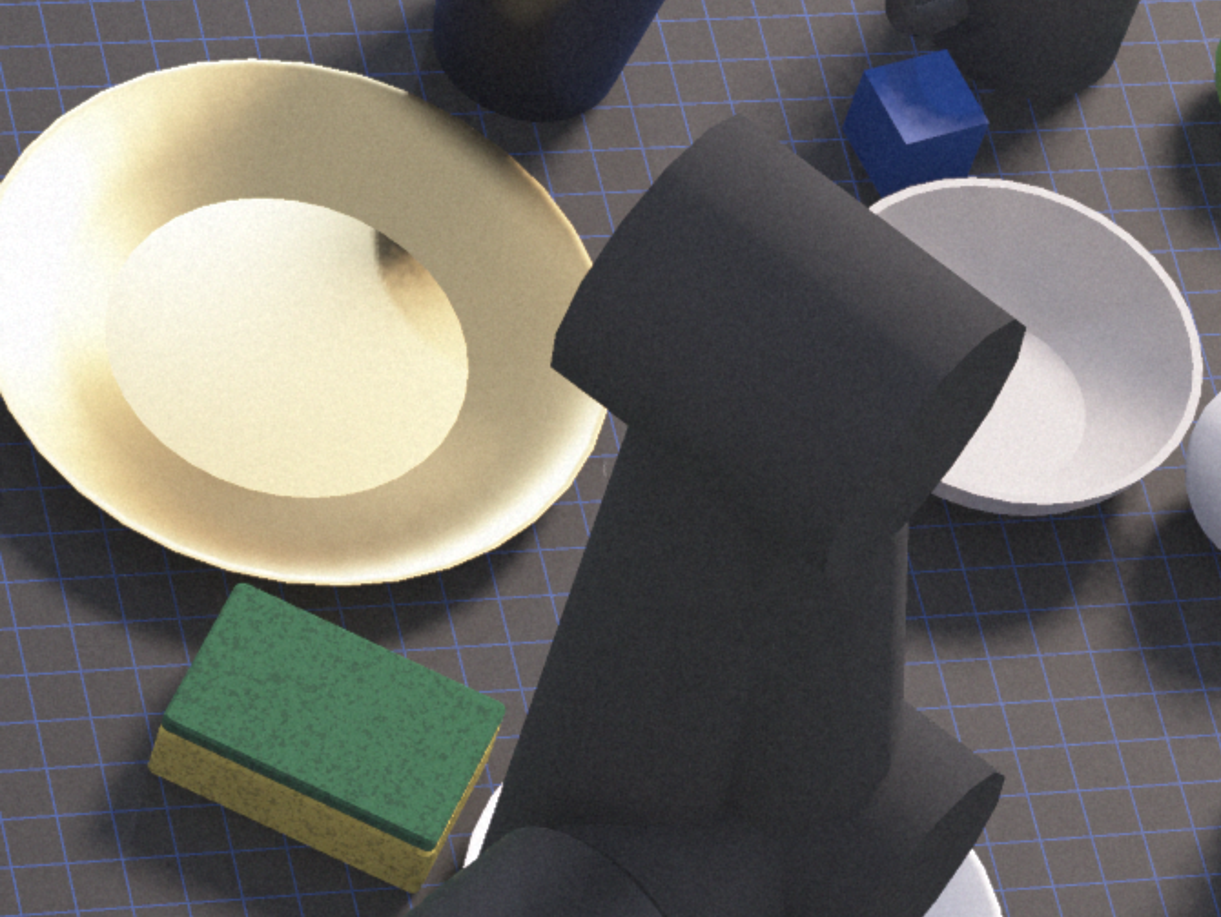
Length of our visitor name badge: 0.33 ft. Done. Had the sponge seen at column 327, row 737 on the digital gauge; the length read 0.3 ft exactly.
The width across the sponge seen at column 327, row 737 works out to 0.2 ft.
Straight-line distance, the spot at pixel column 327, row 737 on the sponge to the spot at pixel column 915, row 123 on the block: 1.1 ft.
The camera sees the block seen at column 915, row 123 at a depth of 9.5 ft.
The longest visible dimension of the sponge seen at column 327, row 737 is 0.3 ft.
